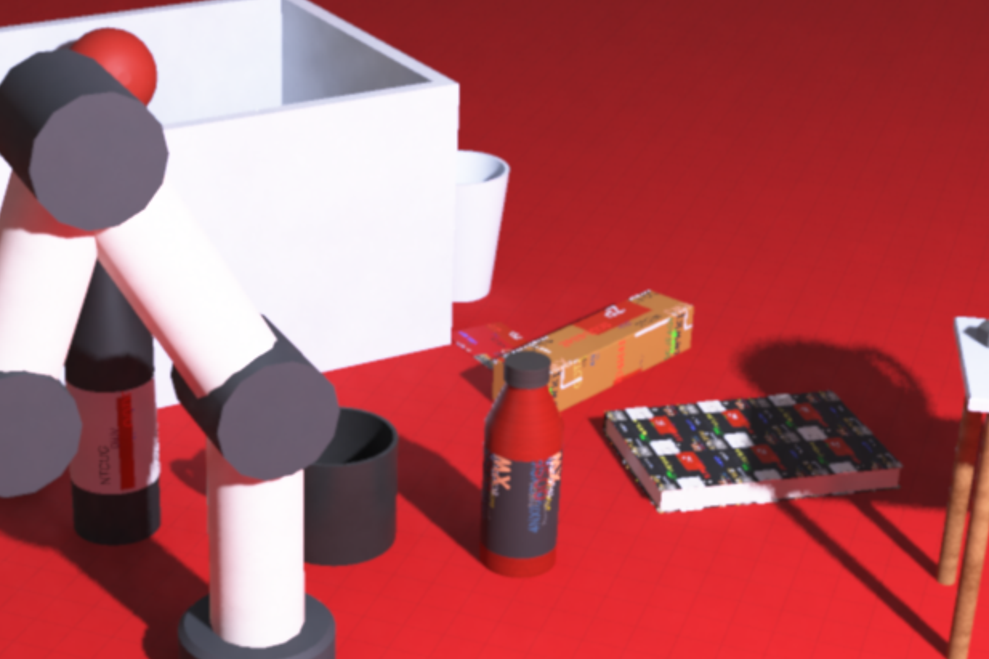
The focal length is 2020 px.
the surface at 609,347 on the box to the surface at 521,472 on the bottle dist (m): 0.3
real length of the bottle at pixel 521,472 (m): 0.15
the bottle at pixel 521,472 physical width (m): 0.05
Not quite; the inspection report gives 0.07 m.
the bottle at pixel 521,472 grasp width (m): 0.07
